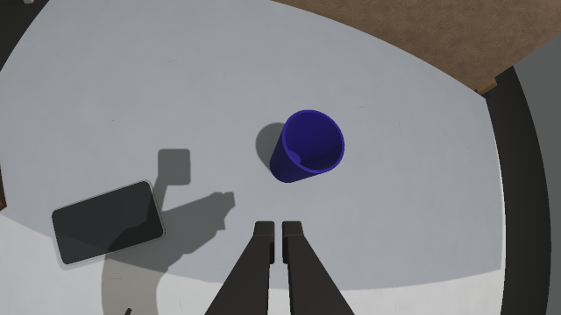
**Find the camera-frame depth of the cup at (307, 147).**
about 318 millimeters

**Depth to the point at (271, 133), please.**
about 346 millimeters

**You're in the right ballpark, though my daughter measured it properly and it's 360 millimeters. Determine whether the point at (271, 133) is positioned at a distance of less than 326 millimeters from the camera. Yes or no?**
no

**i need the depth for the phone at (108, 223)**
about 255 millimeters

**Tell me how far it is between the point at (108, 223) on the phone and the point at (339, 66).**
about 449 millimeters

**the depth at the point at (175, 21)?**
about 376 millimeters

